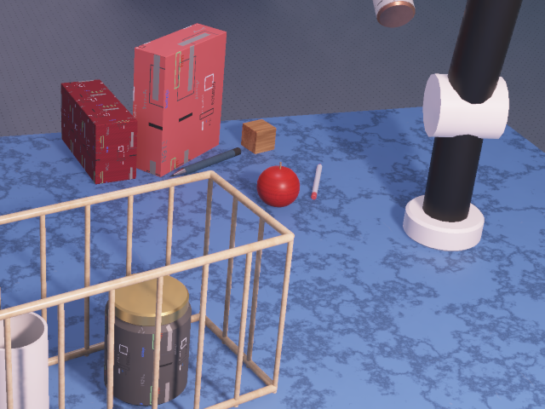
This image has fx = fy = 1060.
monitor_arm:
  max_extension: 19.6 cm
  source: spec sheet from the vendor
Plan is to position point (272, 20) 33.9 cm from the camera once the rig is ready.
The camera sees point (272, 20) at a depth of 451.7 cm.
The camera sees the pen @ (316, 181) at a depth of 157.7 cm.
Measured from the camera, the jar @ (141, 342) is 105.4 cm away.
